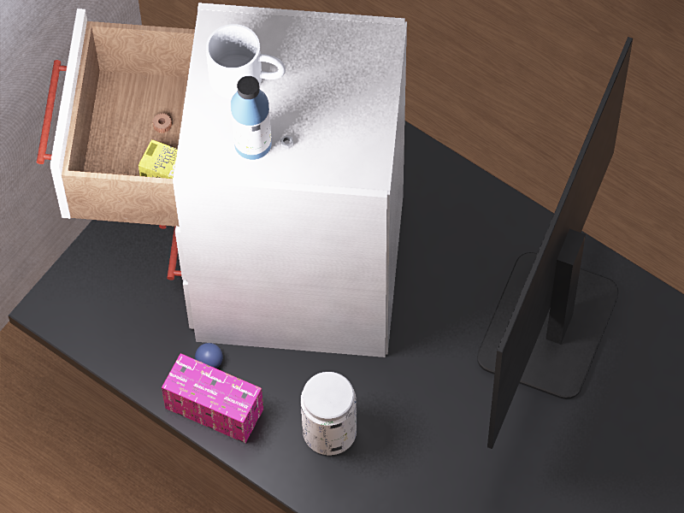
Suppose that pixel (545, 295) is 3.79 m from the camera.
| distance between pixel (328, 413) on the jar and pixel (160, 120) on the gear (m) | 0.5 |
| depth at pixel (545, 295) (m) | 3.79 |
